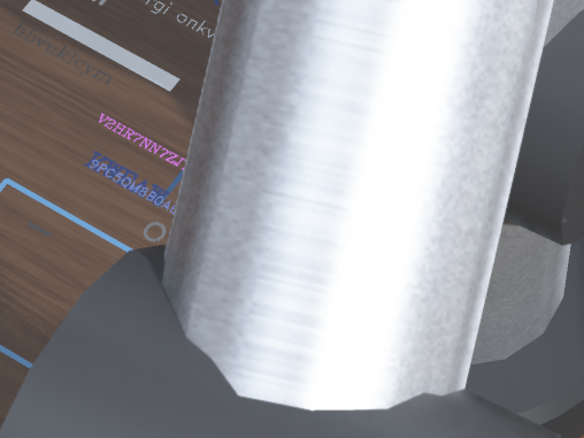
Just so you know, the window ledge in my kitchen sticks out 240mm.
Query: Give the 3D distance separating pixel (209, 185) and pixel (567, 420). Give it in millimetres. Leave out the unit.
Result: 308
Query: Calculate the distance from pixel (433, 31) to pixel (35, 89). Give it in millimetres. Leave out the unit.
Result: 405
